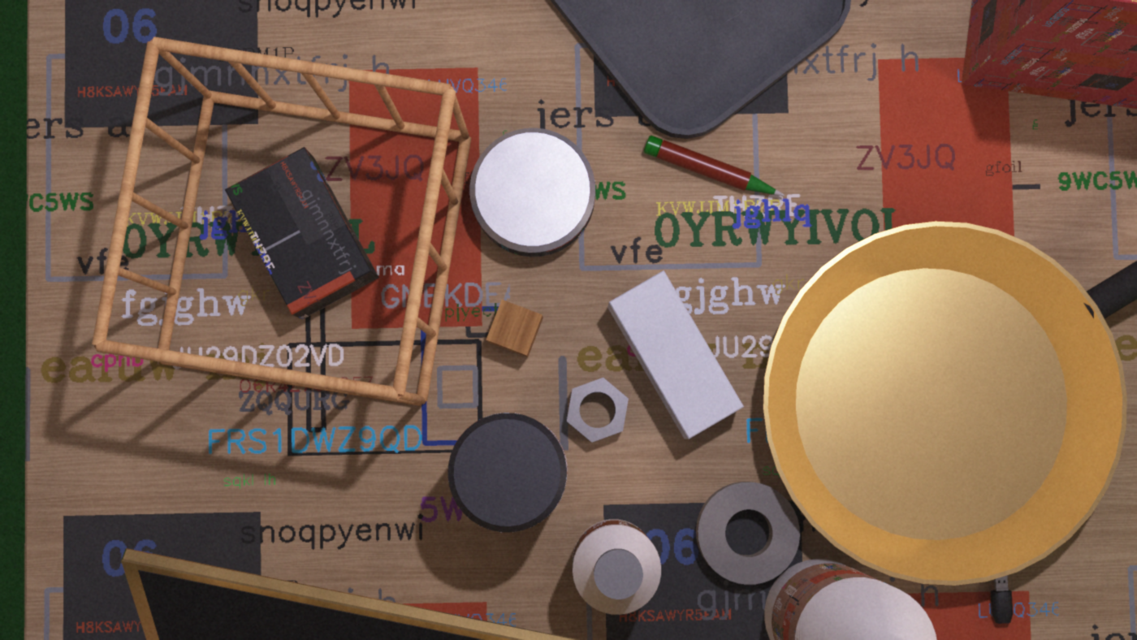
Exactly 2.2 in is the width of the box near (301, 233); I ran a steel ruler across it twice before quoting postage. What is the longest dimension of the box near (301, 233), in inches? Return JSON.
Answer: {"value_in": 3.5}
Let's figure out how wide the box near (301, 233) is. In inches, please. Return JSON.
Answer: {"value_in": 2.2}
